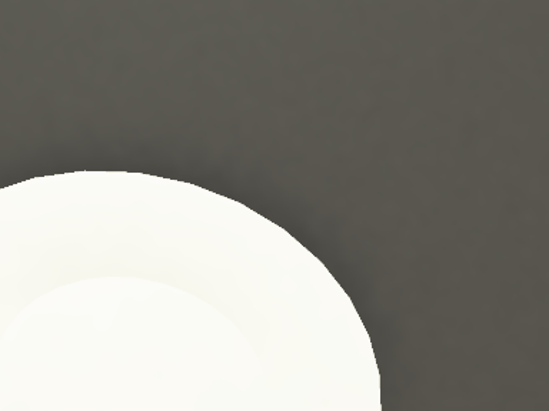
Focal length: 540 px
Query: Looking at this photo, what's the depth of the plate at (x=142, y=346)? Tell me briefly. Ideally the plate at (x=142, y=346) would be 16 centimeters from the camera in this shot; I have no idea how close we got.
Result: 25.2 centimeters, roughly.
